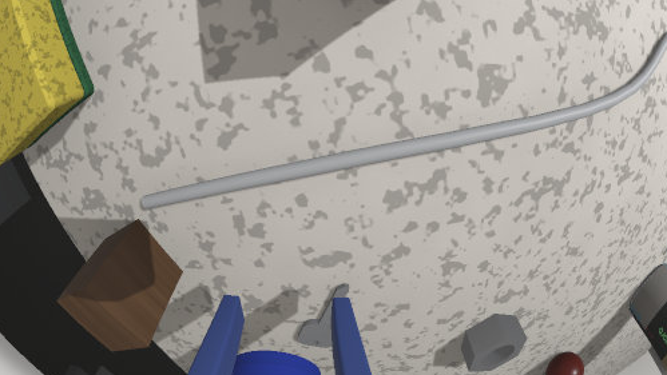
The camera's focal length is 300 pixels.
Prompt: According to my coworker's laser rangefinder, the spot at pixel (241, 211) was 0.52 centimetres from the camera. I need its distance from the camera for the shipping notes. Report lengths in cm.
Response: That 0.52 centimetres doesn't fit this picture. I'd estimate 12 centimetres.

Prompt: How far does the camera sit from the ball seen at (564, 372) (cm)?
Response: 18.4 centimetres

